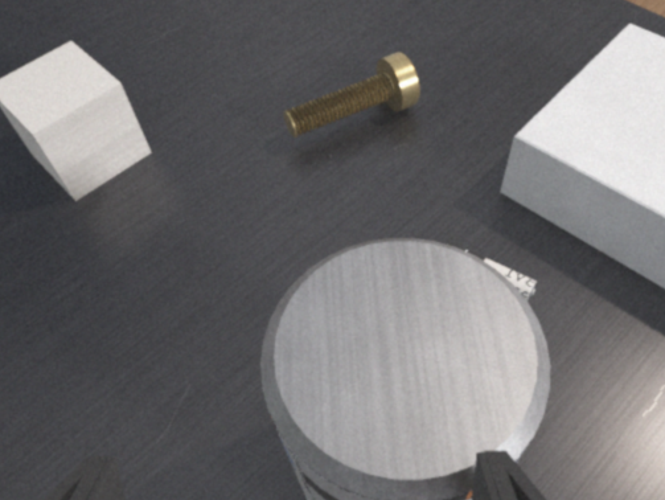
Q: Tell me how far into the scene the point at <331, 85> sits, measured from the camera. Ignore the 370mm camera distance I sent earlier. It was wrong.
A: The depth is 378mm.
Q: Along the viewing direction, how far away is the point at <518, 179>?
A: It's roughly 305mm from the lens.
